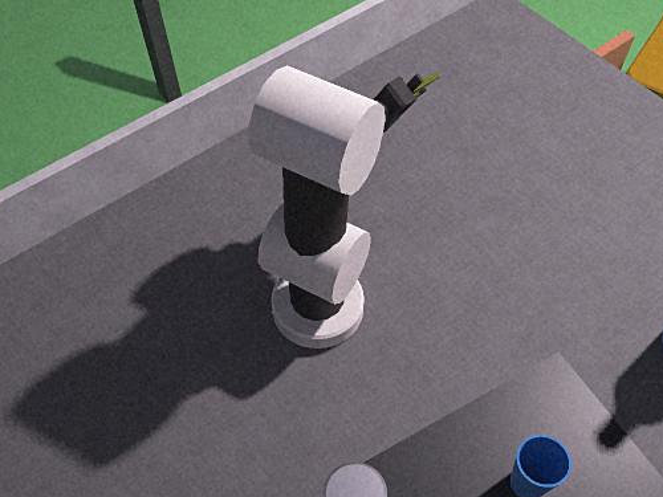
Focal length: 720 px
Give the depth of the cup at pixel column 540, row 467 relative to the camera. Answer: Approximately 935 millimeters.
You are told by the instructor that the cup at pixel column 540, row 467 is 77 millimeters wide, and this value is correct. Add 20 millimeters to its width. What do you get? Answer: 97 millimeters.
